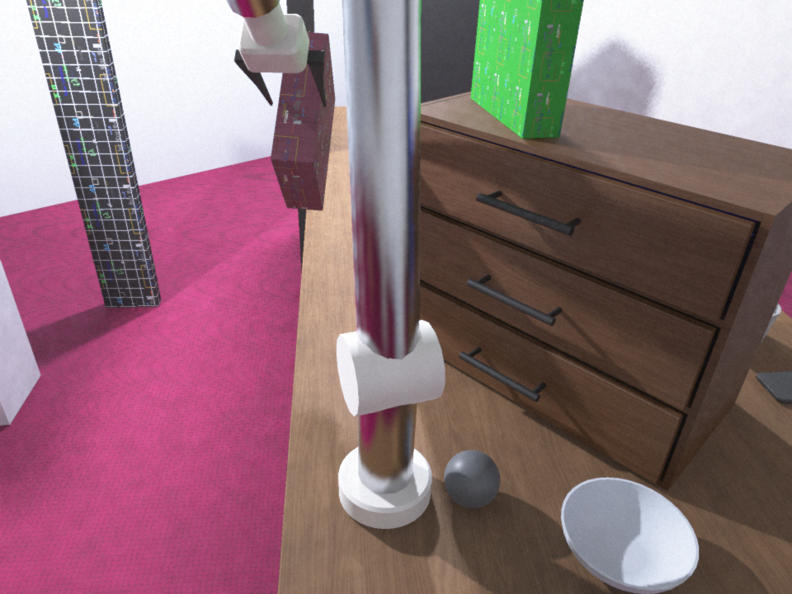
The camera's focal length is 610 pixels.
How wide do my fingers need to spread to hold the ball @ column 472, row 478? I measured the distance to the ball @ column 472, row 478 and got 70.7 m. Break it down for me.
70.7 m can't be right, so I'll go by the picture.
Distance from the camera ≈ 70.7 cm
Endpoints: (451, 459), (492, 499)
Size in the image = √((492 − 451)² + (499 − 459)²) = 57 px
Real size = distance from the camera × size in the image / focal length = 70.7 × 57 / 610 = 6.6 cm
